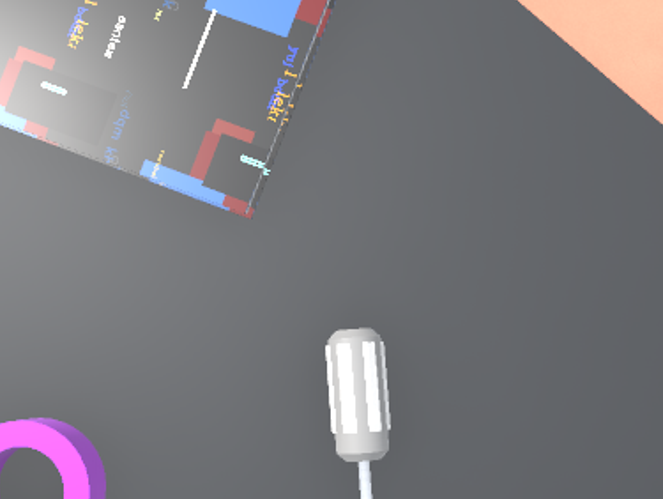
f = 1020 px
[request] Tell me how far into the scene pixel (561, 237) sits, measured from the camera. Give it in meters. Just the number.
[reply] 0.366
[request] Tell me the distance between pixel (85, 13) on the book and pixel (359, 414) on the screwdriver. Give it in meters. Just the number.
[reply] 0.177
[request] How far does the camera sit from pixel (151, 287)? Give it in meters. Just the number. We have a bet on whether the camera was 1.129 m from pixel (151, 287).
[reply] 0.377
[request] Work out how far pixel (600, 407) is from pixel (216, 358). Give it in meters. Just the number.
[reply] 0.139
